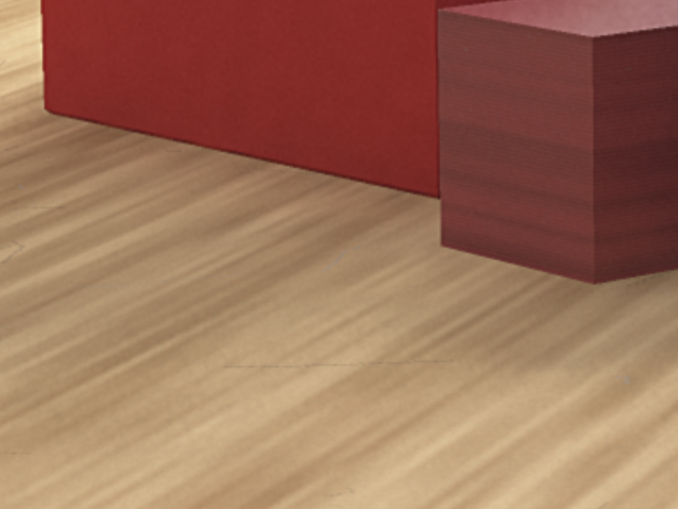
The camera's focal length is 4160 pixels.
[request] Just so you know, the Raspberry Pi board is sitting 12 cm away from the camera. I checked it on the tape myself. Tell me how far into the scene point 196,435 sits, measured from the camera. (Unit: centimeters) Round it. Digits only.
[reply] 52
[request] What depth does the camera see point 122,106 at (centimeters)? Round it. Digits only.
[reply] 74
